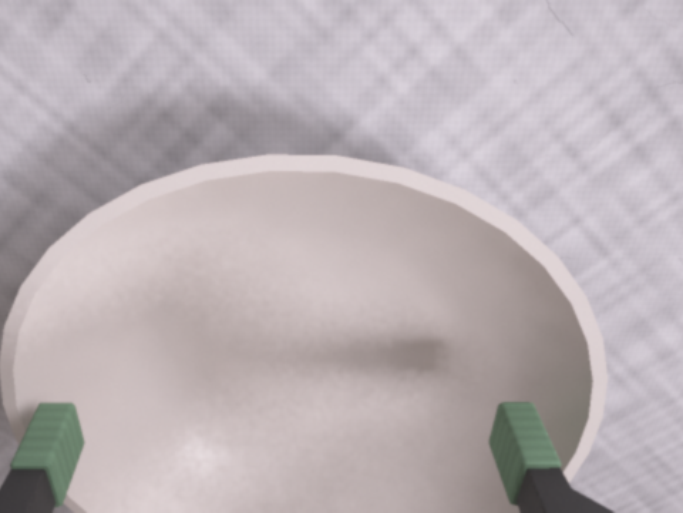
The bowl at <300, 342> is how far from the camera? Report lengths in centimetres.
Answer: 16.1 centimetres.
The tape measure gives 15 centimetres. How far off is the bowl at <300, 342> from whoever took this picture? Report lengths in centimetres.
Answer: 15 centimetres.
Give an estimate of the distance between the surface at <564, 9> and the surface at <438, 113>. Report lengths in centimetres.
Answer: 2.8 centimetres.
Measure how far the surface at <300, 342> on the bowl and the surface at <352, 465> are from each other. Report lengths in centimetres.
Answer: 4.3 centimetres.
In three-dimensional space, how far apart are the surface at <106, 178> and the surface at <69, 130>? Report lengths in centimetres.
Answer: 1.2 centimetres.
